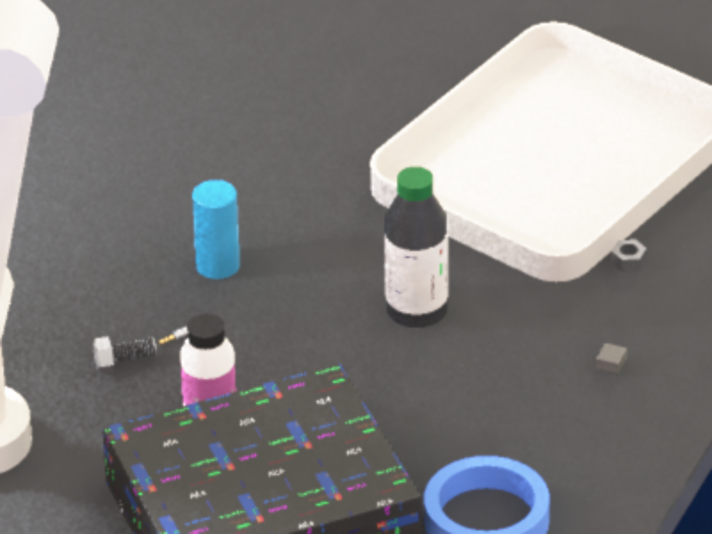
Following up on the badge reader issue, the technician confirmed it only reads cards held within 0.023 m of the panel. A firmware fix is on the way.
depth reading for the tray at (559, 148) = 3.85 m
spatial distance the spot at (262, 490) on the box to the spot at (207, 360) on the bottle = 0.15 m
